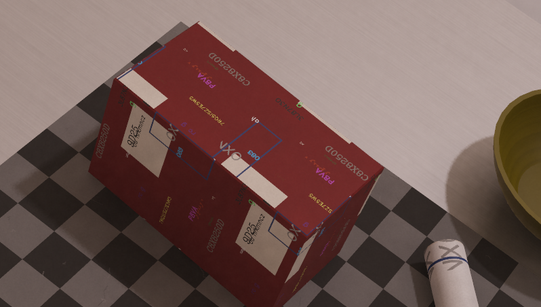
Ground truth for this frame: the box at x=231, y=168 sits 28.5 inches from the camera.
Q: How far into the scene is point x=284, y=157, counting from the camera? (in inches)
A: 29.1
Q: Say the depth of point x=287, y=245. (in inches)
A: 28.4
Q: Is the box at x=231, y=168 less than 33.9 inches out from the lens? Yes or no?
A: yes
